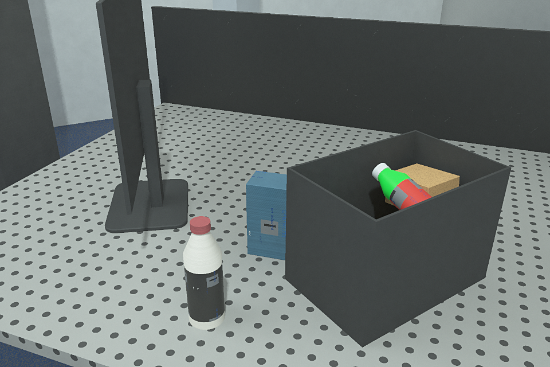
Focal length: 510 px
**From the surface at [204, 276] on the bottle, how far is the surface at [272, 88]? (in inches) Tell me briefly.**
The distance is about 39.1 inches.

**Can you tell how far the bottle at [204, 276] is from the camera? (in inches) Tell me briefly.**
Its depth is about 29.5 inches.

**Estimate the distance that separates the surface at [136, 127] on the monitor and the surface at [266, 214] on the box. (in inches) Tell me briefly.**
Around 11.9 inches, point to point.

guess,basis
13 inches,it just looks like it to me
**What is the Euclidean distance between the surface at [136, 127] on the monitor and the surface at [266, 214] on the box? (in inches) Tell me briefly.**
About 11.9 inches apart.

